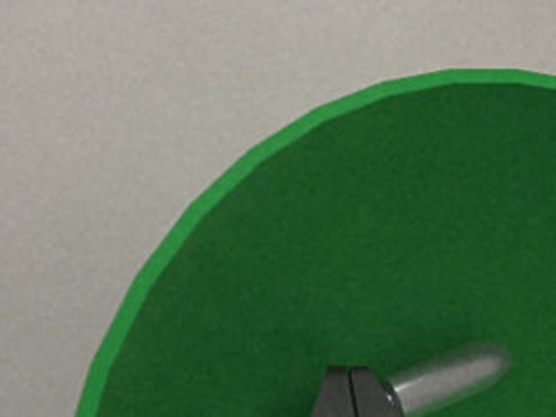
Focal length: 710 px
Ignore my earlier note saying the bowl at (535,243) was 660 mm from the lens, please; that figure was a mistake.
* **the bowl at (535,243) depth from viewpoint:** 178 mm
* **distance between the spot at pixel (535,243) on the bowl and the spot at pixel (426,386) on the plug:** 46 mm
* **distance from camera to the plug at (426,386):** 167 mm
